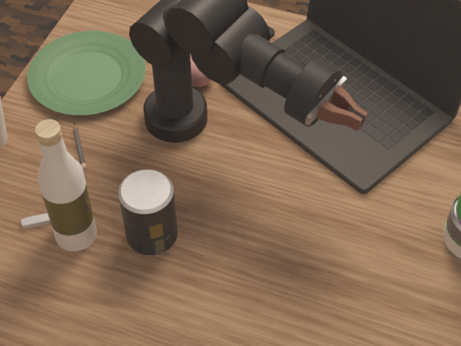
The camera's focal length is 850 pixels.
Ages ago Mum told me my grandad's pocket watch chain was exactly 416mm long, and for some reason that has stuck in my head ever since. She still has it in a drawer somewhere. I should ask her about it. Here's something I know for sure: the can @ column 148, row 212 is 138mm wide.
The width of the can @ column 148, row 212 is 138mm.
